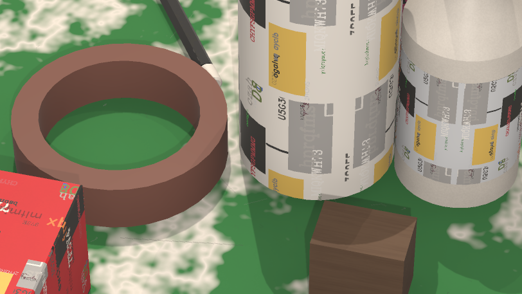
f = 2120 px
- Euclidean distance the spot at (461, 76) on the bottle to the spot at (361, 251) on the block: 8.9 cm
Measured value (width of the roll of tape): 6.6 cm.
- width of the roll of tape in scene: 6.6 cm
